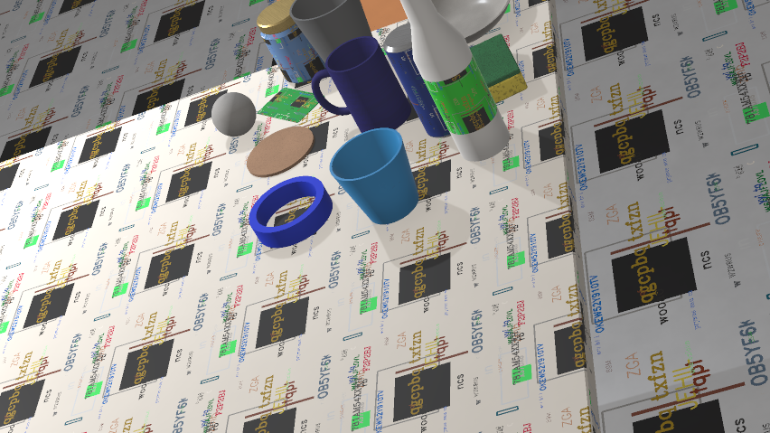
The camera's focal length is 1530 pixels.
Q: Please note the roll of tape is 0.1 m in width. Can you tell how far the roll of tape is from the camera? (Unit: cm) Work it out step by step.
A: True span = 10.0 cm (as stated)
Opposite edges: (255, 232), (326, 191)
Span in pixels = √((326 − 255)² + (232 − 191)²) = 82 px
Depth = focal length × true span / span in pixels = 1530 × 10.0 / 82 = 186.6 cm
